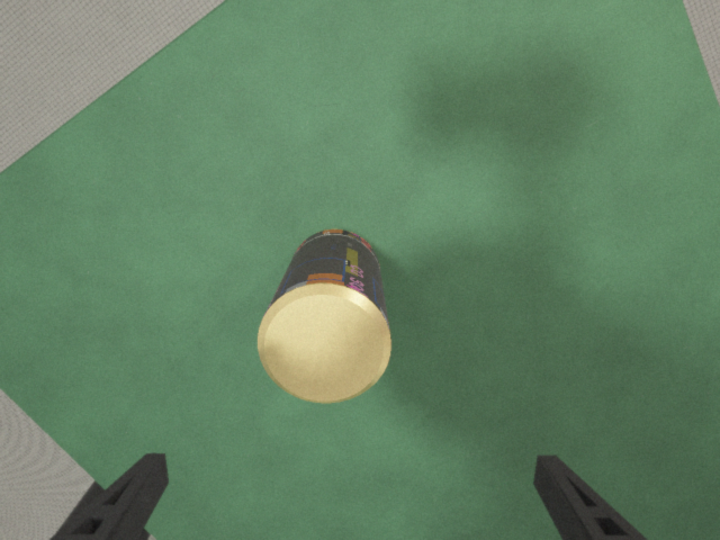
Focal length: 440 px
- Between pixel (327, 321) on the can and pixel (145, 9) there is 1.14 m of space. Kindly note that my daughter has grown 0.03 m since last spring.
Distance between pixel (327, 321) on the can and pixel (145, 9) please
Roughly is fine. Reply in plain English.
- Using the given value, 1.14 m.
